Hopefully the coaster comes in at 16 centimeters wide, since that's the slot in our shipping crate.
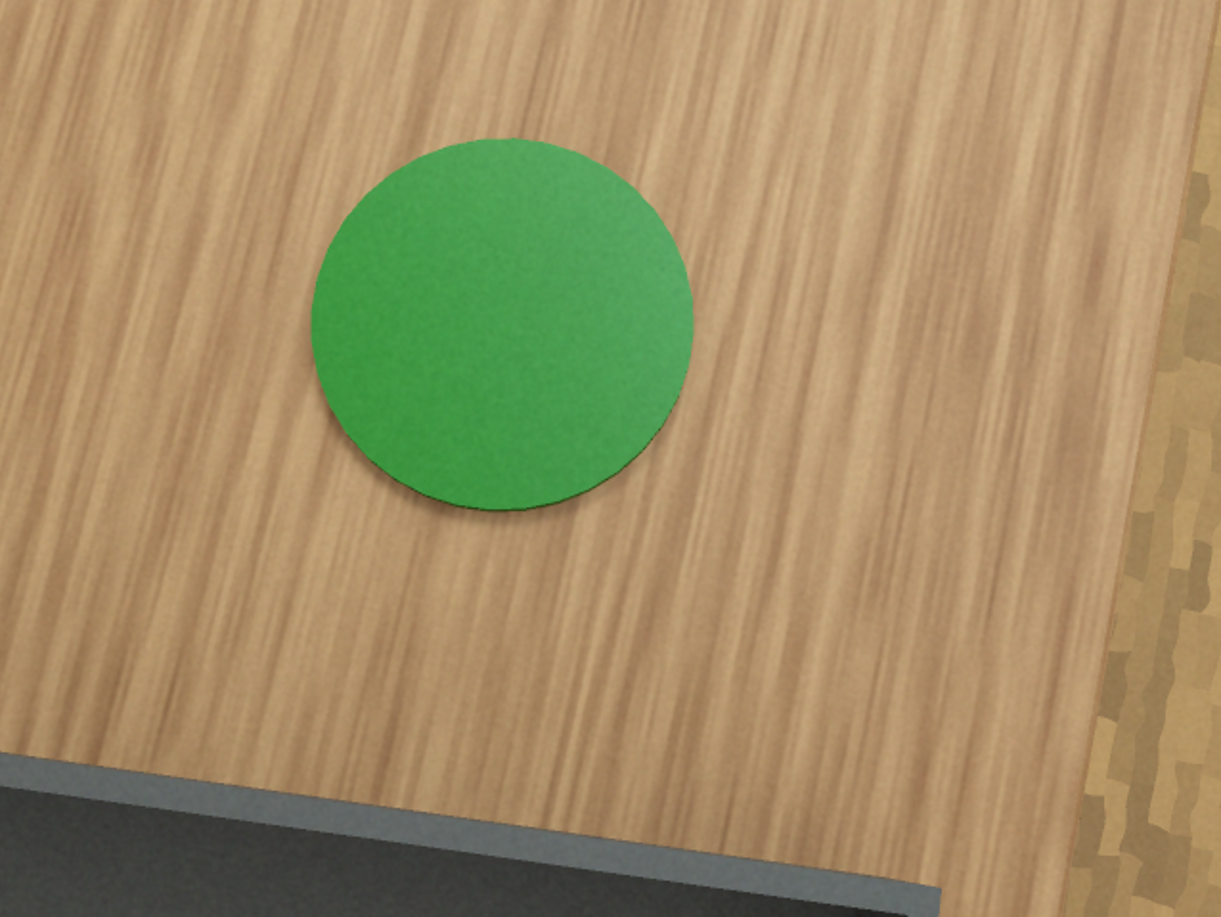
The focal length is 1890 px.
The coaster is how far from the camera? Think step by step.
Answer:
Actual size ≈ 9.2 cm
Opposite edges: (312, 334), (692, 314)
Size in the image = √((692 - 312)² + (334 - 314)²) = 381 px
Distance from the camera = focal length × actual size / size in the image = 1890 × 9.2 / 381 = 45.6 cm
